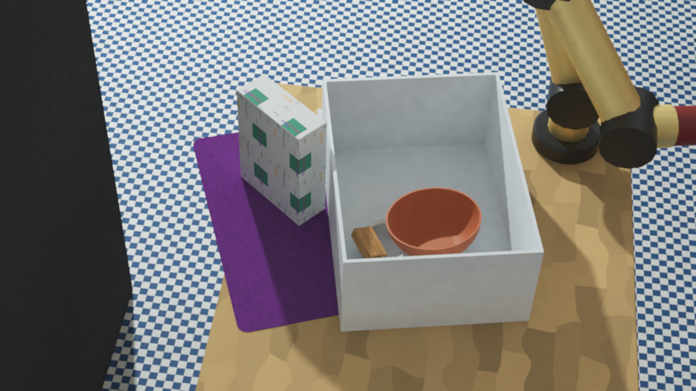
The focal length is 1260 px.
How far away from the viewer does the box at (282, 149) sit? 2.03 m.
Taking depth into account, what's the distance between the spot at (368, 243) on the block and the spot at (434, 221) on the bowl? 0.13 m.
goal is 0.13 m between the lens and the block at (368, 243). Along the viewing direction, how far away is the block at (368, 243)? 2.03 m.
